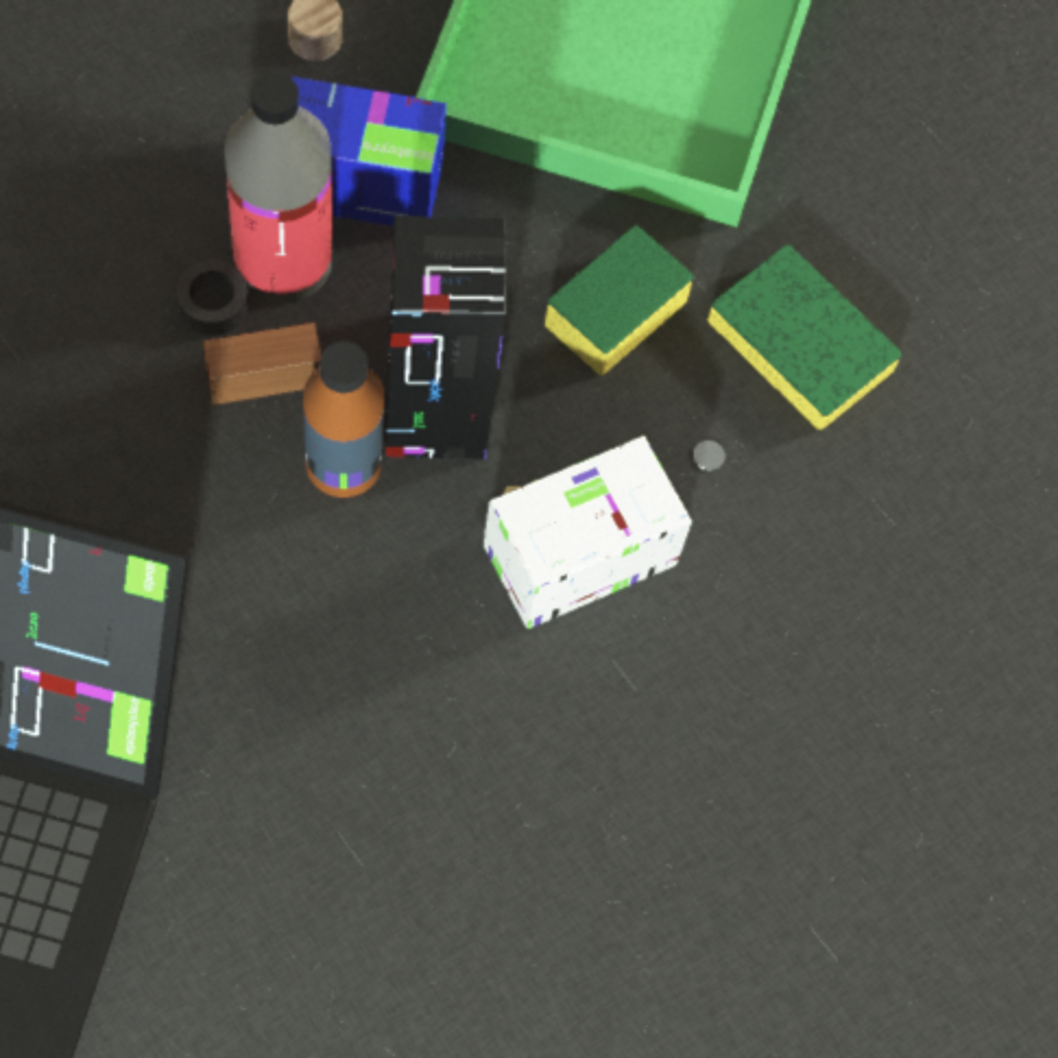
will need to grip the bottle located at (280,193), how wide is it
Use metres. 0.07 m wide.
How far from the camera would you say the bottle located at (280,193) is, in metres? The camera is 1.47 m from the bottle located at (280,193).
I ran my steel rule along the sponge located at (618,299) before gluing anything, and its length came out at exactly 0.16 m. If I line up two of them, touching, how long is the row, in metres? That would be 0.32 m.
